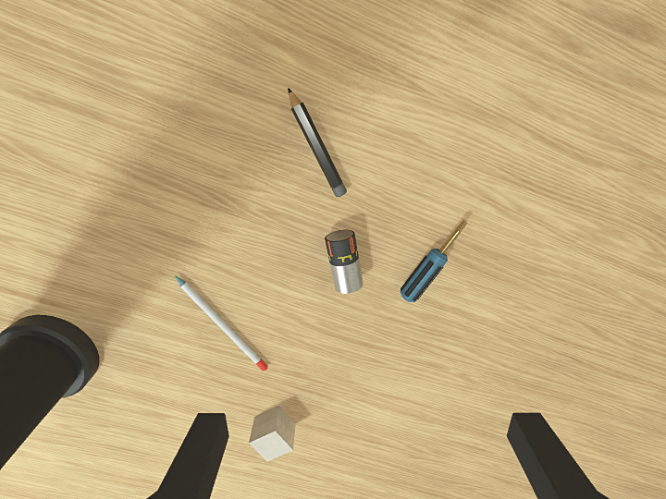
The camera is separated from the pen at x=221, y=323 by 34.5 cm.
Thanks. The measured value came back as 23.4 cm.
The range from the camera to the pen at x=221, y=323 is 23.4 cm.
